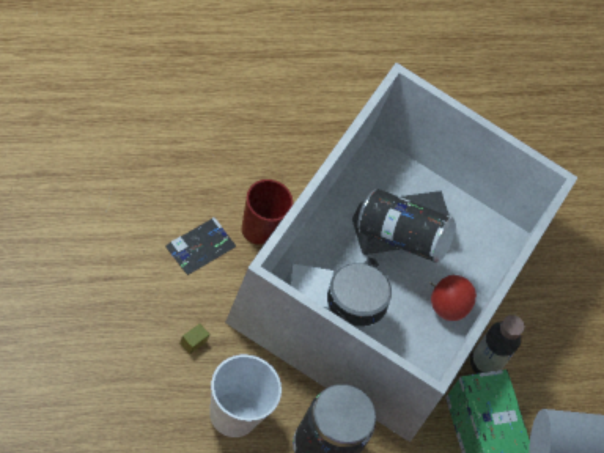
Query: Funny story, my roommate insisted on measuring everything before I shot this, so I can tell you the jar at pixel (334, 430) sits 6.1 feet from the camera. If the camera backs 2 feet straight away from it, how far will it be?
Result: 8.1 feet
